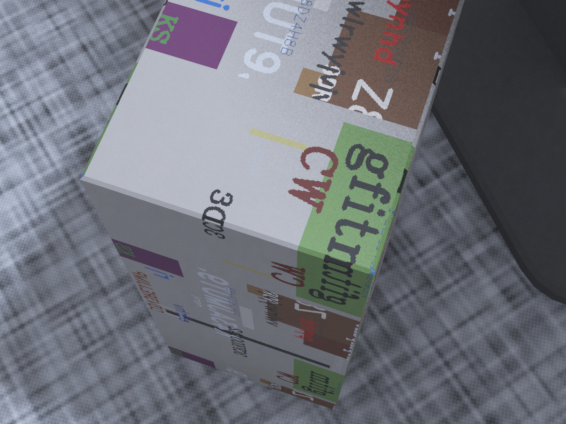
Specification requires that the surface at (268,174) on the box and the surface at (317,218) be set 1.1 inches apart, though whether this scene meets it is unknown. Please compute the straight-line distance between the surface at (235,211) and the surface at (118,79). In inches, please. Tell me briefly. Approximately 8.2 inches.
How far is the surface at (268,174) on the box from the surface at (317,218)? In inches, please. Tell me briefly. Around 0.5 inches, point to point.
